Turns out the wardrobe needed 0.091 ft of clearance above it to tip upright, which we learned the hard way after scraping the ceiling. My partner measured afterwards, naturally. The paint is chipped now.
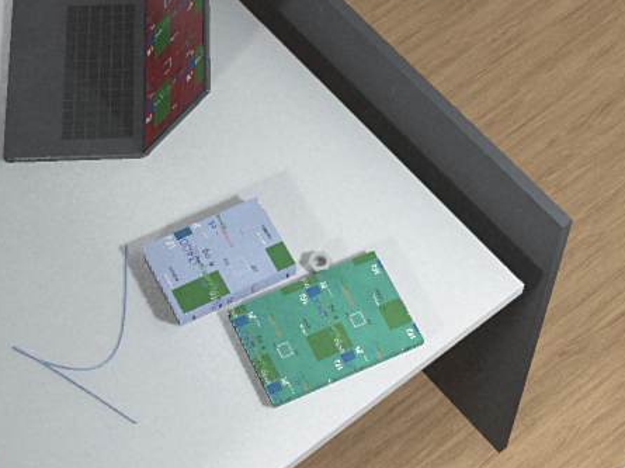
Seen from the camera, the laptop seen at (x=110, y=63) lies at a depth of 8.5 ft.
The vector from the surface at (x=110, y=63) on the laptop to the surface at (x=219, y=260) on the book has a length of 1.4 ft.
